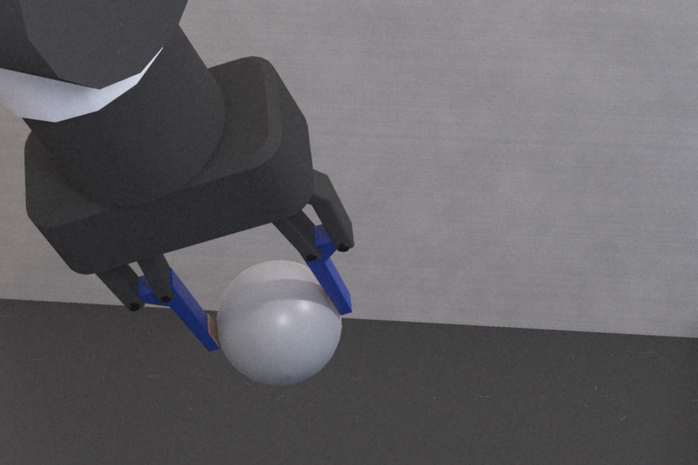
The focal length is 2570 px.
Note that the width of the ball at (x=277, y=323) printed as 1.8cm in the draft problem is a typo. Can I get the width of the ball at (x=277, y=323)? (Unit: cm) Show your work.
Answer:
Distance from the camera ≈ 115.2 cm
Edge pixels: (227, 357), (325, 292)
Span in pixels = √((325 − 227)² + (357 − 292)²) = 118 px
Real span = distance from the camera × span in pixels / focal length = 115.2 × 118 / 2570 = 5.3 cm
